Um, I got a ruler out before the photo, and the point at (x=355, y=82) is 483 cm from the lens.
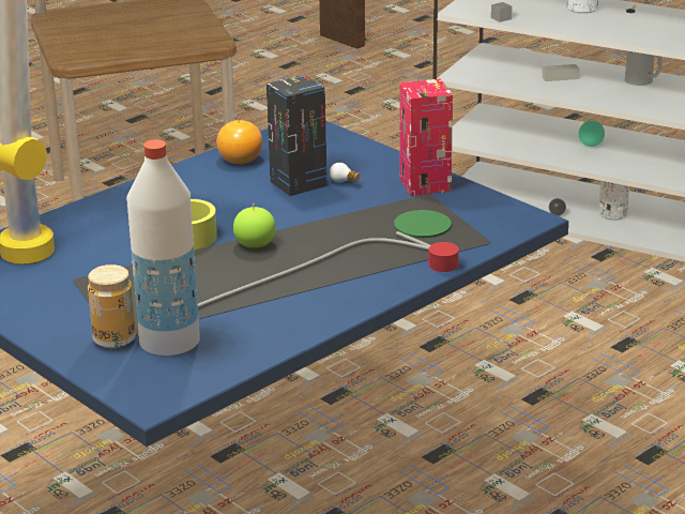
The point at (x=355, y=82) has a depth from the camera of 483 cm.
